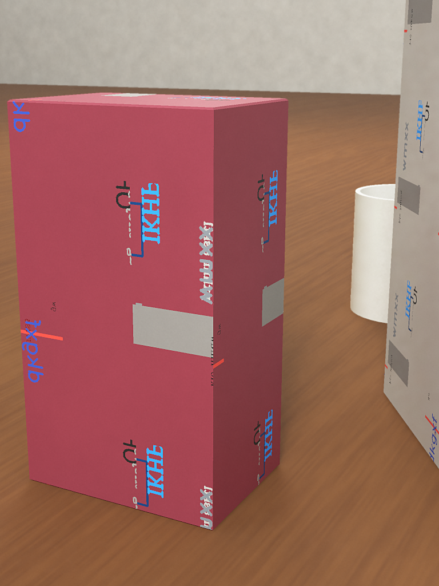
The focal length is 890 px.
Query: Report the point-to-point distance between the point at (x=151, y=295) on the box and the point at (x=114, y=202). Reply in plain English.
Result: About 38 millimetres apart.
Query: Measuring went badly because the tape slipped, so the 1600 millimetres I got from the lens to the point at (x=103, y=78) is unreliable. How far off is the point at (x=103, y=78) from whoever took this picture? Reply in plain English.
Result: Roughly 4166 millimetres.
